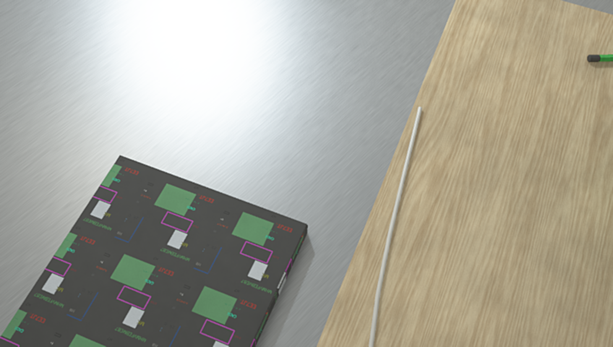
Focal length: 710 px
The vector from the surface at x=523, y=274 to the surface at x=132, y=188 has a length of 31 centimeters.
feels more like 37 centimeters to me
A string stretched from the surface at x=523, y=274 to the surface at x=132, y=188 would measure 31 centimeters.
